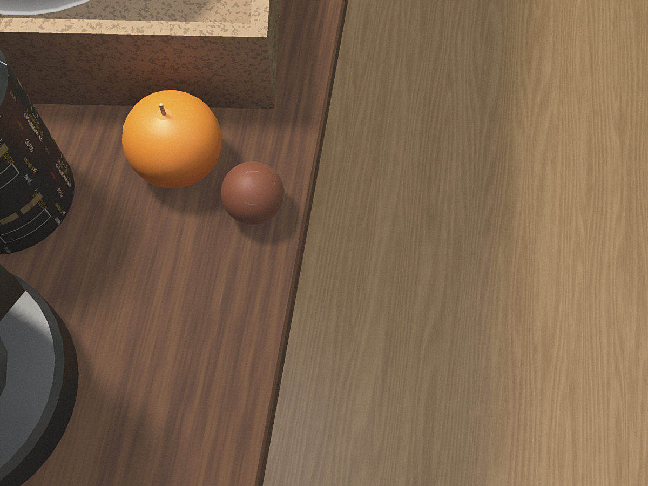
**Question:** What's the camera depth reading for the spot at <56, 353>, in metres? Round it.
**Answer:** About 0.42m from the camera.

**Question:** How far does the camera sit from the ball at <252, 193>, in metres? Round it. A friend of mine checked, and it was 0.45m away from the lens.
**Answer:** 0.45m from the camera.

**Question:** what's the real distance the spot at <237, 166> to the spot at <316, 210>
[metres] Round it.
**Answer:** Straight line: 0.7m.

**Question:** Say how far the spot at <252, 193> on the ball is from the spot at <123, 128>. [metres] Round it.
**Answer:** I get 0.09m.

